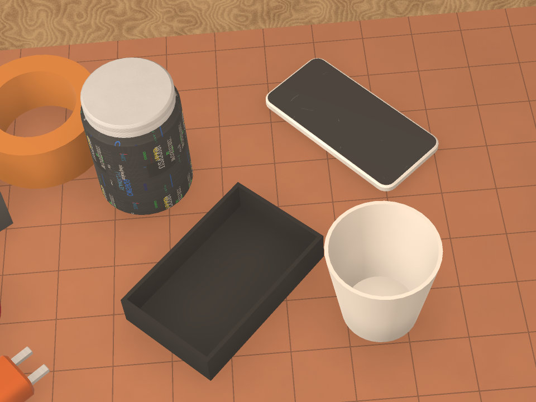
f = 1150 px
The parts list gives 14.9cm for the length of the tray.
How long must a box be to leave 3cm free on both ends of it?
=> Going by the figure you gave, it's 20.9cm.
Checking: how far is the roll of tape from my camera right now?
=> The camera is 98.3cm from the roll of tape.
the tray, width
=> 9.6cm
